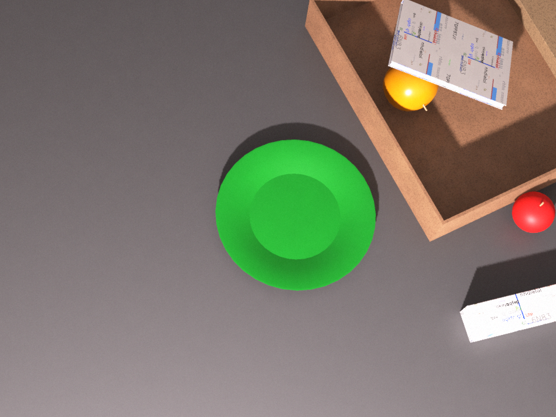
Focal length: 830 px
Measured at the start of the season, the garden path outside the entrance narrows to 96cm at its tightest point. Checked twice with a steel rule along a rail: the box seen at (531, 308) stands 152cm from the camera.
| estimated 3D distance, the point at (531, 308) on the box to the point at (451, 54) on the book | 51cm |
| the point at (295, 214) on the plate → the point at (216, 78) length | 34cm |
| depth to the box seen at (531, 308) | 152cm |
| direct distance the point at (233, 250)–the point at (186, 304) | 13cm |
